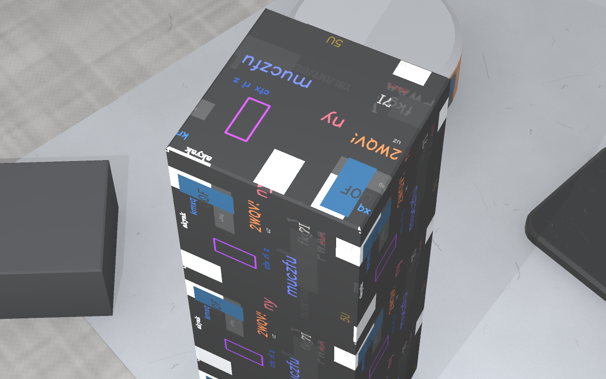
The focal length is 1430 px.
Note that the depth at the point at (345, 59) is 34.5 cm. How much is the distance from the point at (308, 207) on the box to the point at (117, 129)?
21.3 cm.

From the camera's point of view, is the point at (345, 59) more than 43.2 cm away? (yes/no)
No.

